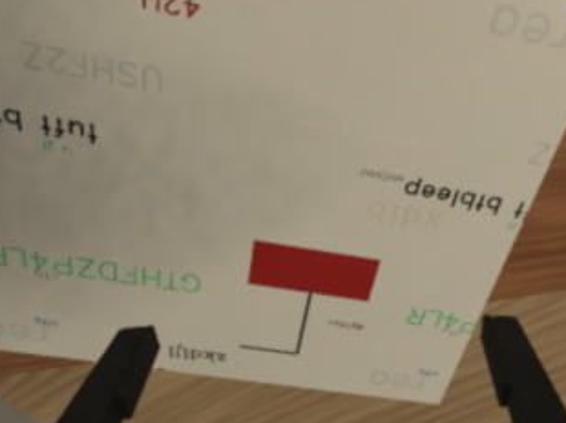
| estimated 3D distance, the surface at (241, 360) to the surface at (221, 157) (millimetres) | 107 |
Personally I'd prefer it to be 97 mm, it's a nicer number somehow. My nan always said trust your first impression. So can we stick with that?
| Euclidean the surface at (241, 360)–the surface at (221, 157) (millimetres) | 107 |
